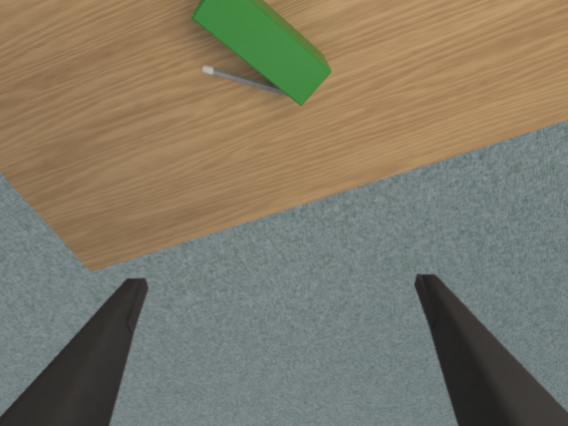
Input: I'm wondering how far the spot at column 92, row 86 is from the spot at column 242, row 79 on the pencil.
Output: About 0.14 meters
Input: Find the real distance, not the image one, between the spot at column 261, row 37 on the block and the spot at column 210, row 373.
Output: About 1.735 meters
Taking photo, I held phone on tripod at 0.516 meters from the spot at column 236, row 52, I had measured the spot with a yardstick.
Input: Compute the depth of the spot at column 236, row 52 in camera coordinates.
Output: 0.516 meters
